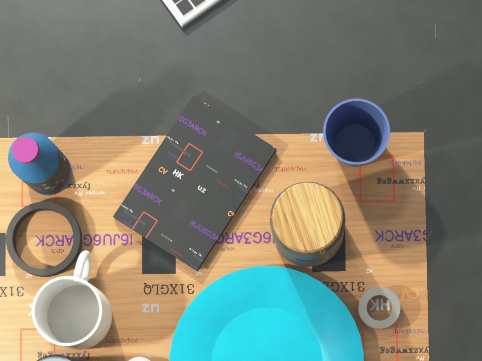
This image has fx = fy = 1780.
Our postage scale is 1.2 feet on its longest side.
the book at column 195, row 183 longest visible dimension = 0.6 feet
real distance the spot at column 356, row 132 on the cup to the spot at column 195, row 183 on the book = 0.7 feet
